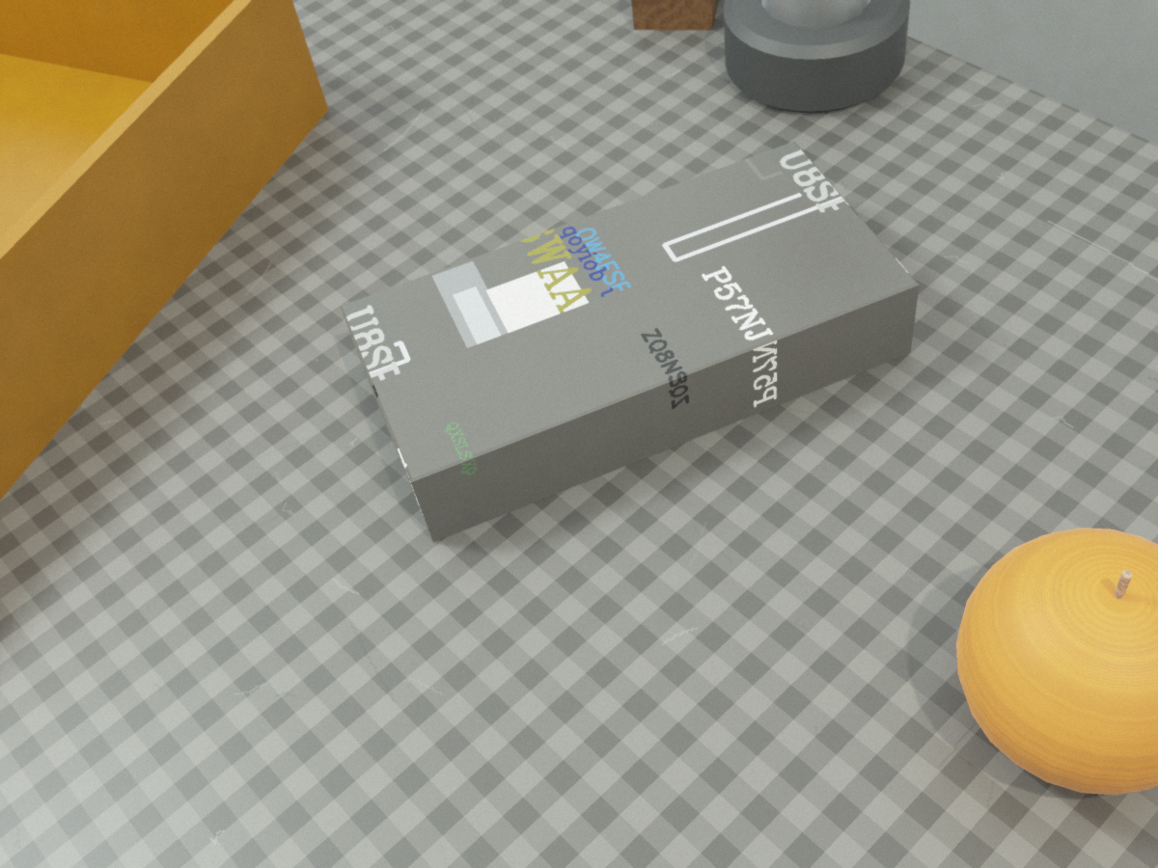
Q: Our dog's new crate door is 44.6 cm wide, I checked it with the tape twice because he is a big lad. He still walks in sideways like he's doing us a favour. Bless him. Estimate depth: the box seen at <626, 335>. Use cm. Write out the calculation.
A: Real size: about 18.8 cm
Opposite edges: (386, 424), (871, 231)
Size in pixels = sqrt((871 - 386)^2 + (424 - 231)^2) = 522 px
Focal length: about 1260 px
Depth = focal length * real size / size in pixels = 1260 * 18.8 / 522 = 45.4 cm
